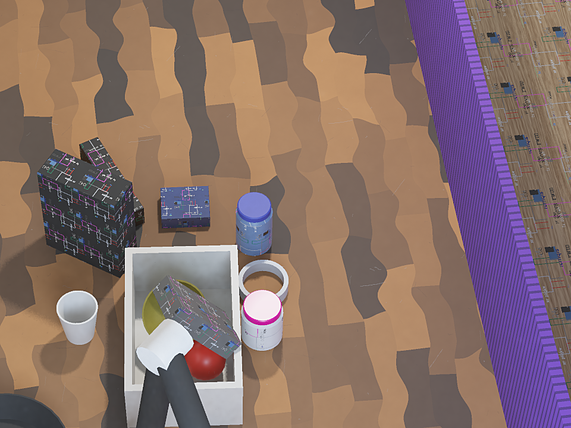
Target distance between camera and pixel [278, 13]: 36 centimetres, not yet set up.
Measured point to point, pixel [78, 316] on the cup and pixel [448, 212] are 73 centimetres apart.
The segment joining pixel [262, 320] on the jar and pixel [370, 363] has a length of 22 centimetres.
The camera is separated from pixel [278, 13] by 395 centimetres.
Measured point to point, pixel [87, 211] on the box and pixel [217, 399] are 42 centimetres apart.
